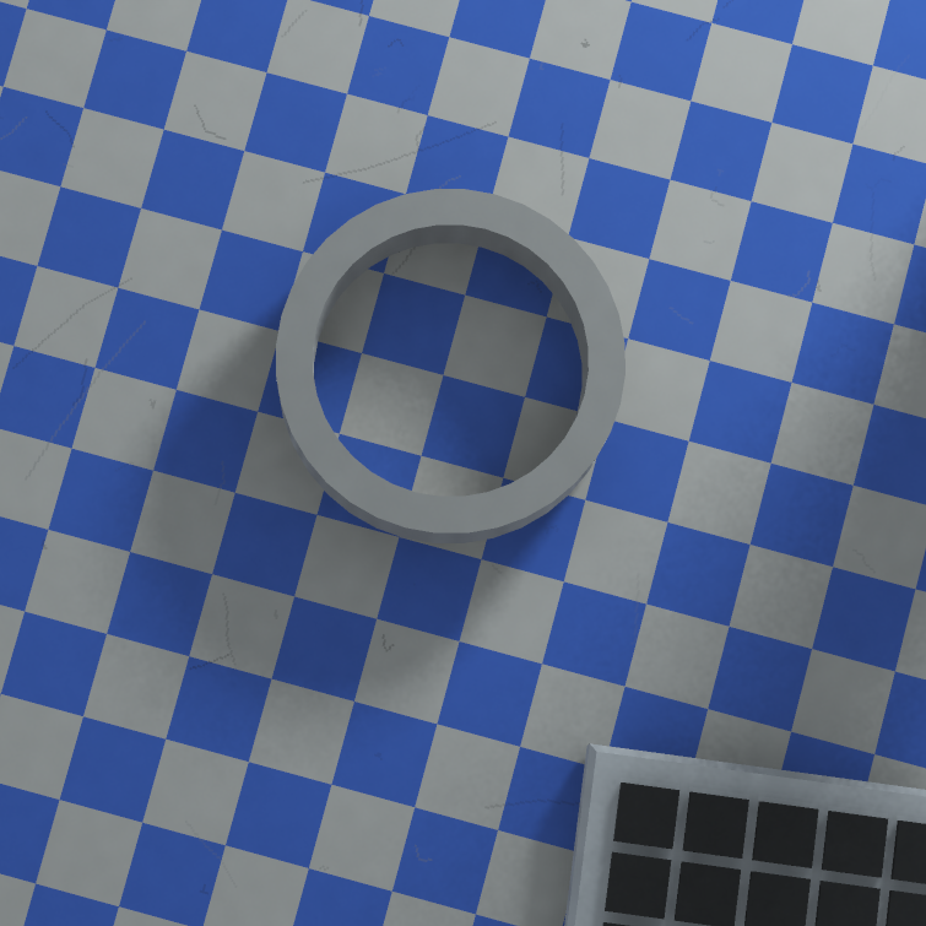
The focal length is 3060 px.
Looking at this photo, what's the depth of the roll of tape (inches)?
About 33.4 inches from the camera.
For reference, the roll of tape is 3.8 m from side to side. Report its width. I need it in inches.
I think there's been a mix-up: it looks like 3.8 inches, not 3.8 m.
